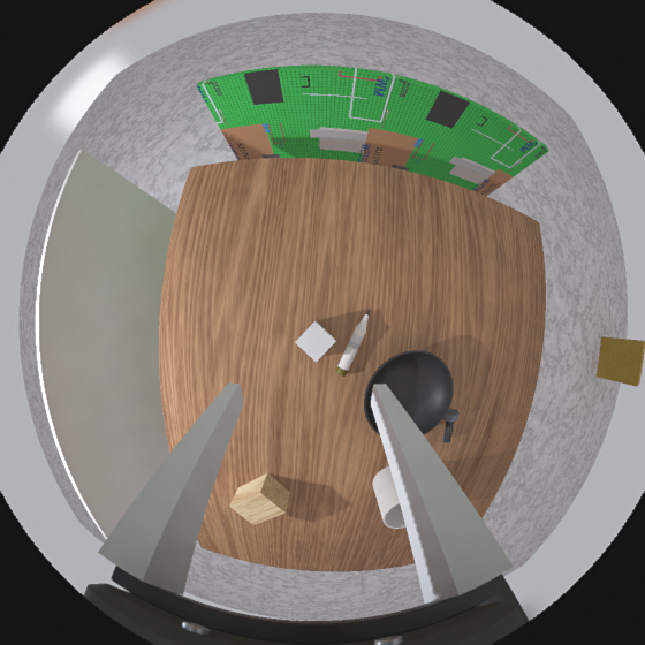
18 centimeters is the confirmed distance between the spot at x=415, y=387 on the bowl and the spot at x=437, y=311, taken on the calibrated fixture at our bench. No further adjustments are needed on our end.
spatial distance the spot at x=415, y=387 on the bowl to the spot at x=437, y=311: 18 centimeters
